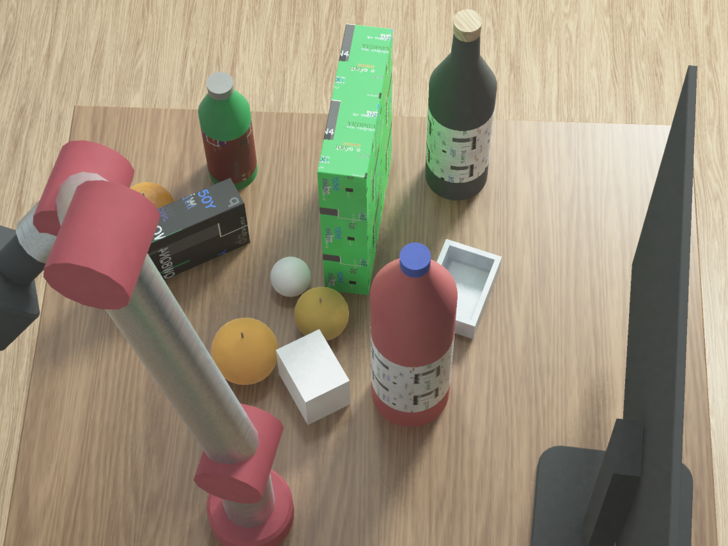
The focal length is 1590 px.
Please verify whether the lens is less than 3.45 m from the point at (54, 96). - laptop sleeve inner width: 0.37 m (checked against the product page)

Yes

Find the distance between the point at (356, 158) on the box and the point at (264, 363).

0.27 m

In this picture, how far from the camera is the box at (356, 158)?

1.64 m

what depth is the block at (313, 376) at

1.73 m

